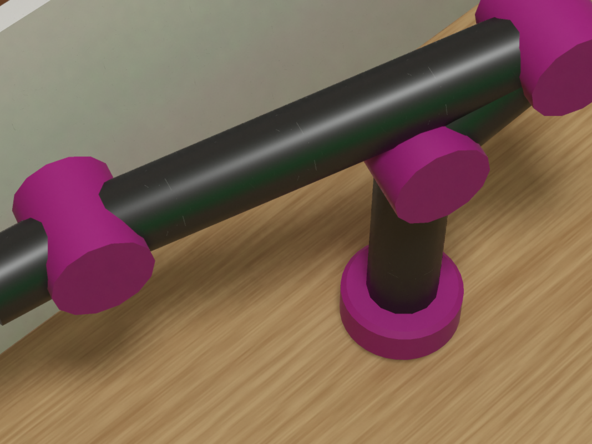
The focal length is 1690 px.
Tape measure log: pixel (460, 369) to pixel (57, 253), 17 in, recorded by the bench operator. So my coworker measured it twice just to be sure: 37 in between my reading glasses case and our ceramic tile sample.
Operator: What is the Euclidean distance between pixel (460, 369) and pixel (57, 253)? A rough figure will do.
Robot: 17 in
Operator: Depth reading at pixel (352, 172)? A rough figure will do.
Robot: ~67 in
